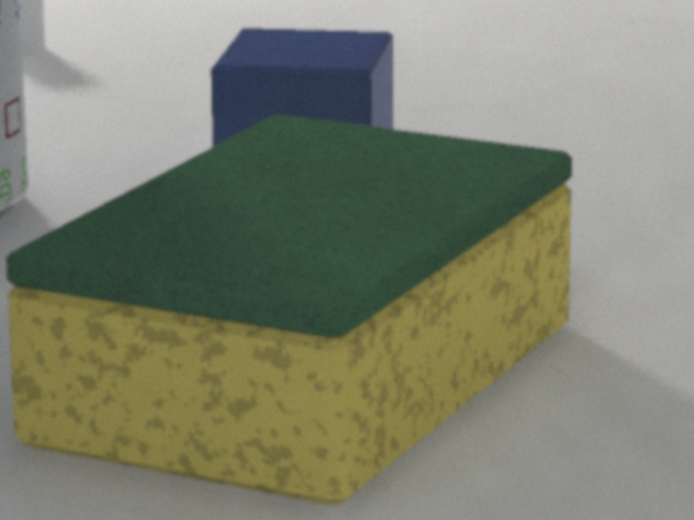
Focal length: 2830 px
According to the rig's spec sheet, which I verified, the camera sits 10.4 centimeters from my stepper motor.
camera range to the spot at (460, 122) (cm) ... 75
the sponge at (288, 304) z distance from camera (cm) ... 49.9
